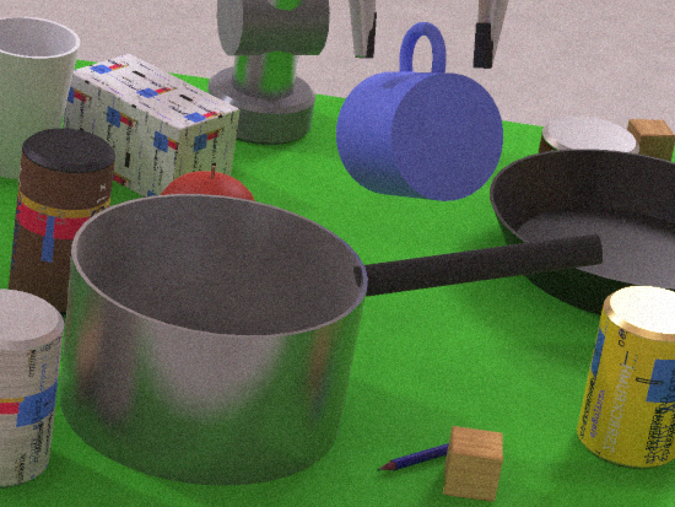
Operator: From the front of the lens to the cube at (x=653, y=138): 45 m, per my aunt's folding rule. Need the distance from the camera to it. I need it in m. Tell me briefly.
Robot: About 2.25 m, going by the photo. Is 45 m a typo?
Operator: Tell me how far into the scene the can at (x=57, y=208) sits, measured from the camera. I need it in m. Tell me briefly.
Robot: The can at (x=57, y=208) sits about 1.85 m away.
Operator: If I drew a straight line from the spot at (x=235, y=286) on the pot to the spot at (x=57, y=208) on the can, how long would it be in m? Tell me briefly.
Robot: Around 0.14 m.
